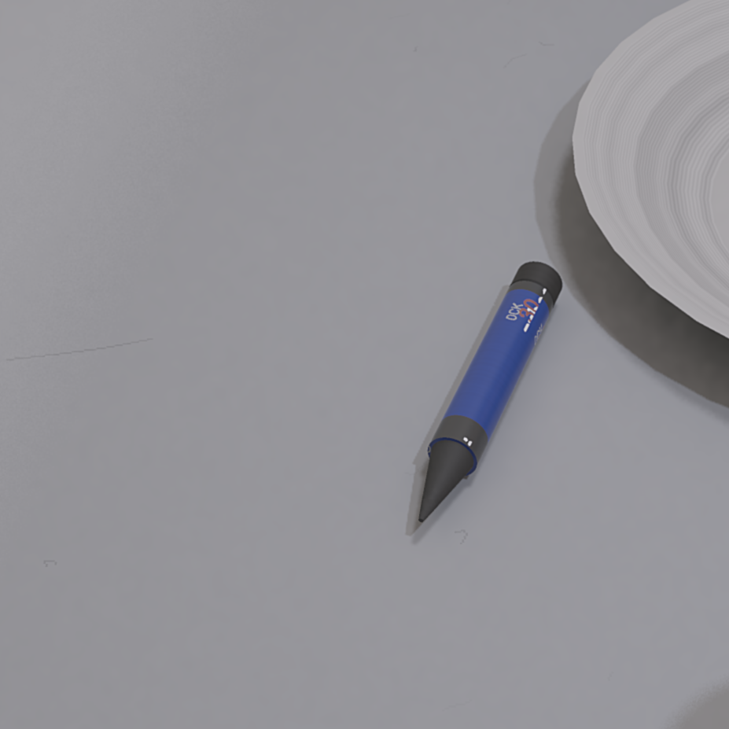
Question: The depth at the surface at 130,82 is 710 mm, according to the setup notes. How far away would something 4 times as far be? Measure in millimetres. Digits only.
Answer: 2840

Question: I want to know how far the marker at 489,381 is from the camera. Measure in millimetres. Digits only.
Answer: 588

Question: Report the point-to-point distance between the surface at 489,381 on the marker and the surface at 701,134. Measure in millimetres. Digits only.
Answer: 138

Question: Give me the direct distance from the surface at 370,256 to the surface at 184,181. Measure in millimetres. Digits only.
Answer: 68

